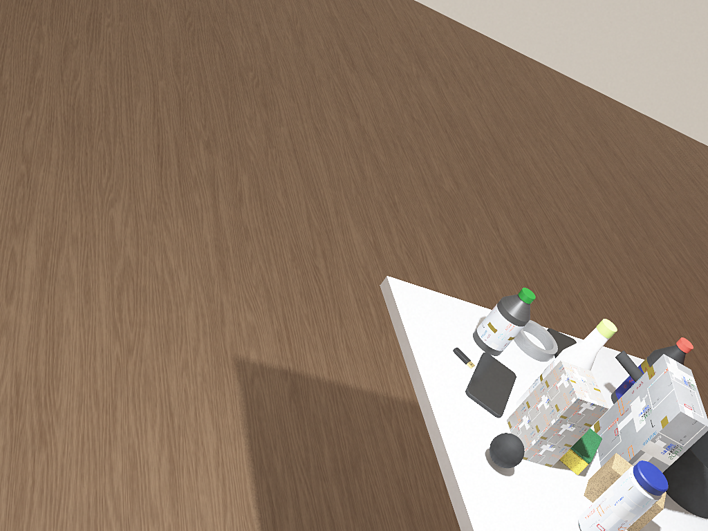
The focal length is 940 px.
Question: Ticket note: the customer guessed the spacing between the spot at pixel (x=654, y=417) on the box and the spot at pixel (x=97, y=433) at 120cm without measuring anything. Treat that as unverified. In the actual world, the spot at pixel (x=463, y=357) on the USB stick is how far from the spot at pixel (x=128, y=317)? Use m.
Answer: 1.01 metres.

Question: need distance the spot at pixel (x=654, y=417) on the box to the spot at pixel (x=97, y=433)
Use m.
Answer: 1.16 metres.

